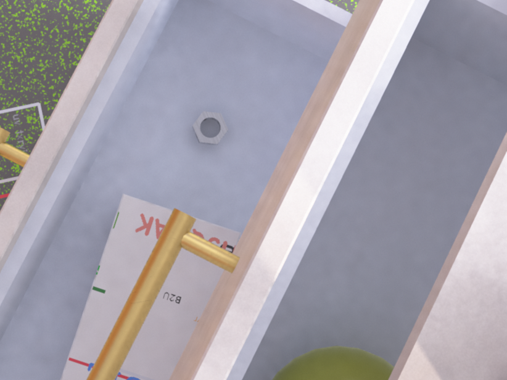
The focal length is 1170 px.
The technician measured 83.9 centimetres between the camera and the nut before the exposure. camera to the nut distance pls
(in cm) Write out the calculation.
Depth: about 83.9 cm (as stated)
No estimate is needed, so the answer is 83.9 cm.
